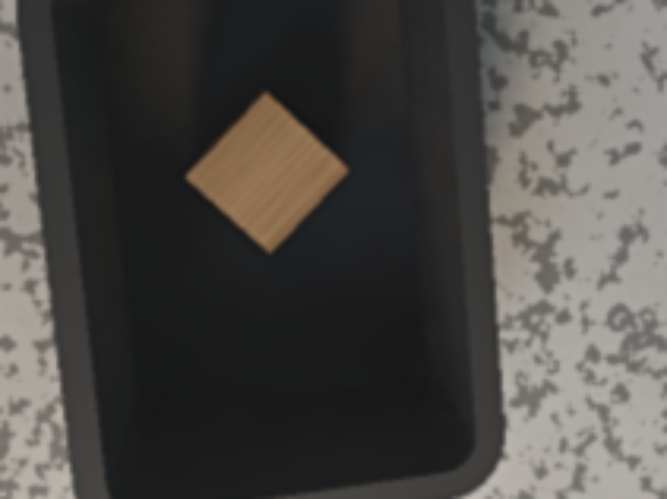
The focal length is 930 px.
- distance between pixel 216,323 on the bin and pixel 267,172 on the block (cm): 6
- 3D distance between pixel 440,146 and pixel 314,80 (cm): 5
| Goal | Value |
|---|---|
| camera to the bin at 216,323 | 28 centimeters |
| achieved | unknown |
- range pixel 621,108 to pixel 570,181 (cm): 3
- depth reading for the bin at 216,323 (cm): 27
